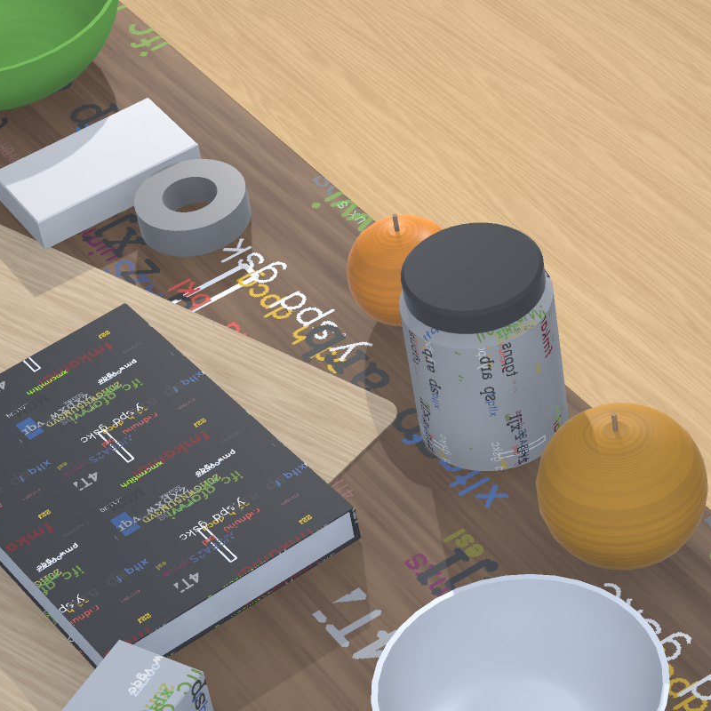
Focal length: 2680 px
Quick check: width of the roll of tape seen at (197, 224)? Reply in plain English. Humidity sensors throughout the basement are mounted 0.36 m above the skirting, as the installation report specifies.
That'd be about 0.06 m.
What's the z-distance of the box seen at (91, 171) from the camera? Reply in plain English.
It's about 1.55 m away.
